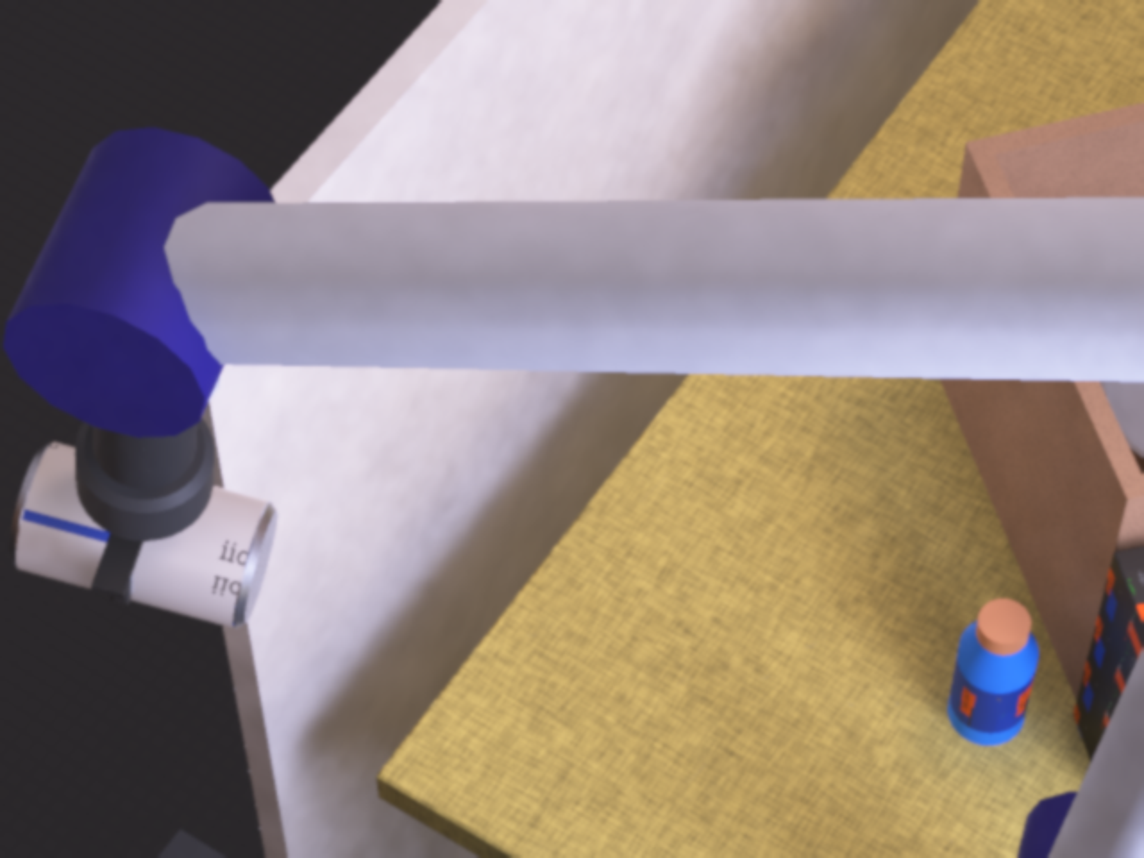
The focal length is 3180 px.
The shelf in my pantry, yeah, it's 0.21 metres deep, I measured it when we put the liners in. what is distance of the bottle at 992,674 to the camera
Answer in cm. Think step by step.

Actual size ≈ 4.5 cm
Edge pixels: (955, 664), (1032, 679)
Apparent size = √((1032 − 955)² + (679 − 664)²) = 78 px
Depth = focal length × actual size / apparent size = 3180 × 4.5 / 78 = 183.5 cm
